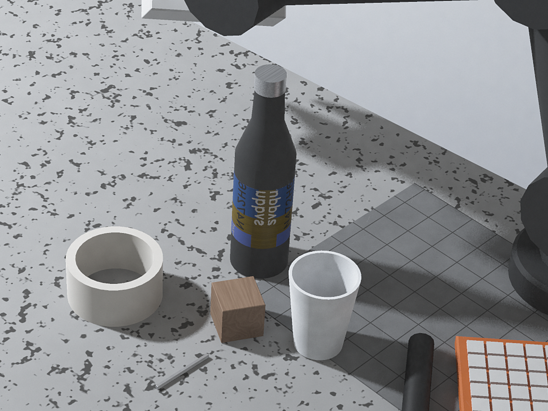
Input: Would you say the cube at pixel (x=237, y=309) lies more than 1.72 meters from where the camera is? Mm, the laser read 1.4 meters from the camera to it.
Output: No.
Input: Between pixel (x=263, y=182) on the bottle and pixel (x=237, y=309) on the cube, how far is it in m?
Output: Straight line: 0.12 meters.
